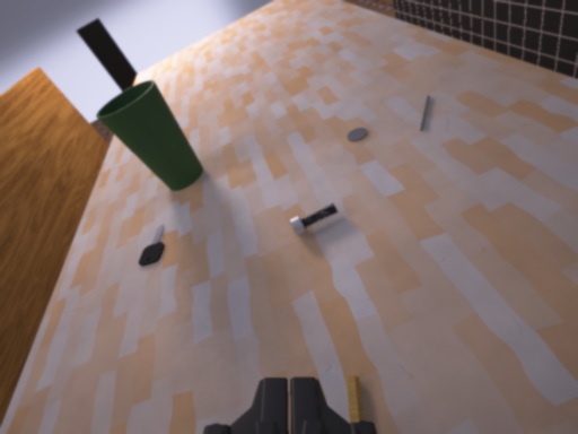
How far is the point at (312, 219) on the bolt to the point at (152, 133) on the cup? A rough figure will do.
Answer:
Between the point at (312, 219) on the bolt and the point at (152, 133) on the cup, the distance is 0.2 m.
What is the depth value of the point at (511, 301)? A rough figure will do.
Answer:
The point at (511, 301) is at a depth of 0.18 m.
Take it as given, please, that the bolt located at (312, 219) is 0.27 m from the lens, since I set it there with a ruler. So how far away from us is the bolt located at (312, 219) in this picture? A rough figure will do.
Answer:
The depth of the bolt located at (312, 219) is 0.27 m.
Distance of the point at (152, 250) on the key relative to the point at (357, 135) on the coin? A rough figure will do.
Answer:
The distance from the point at (357, 135) on the coin to the point at (152, 250) on the key is 0.23 m.
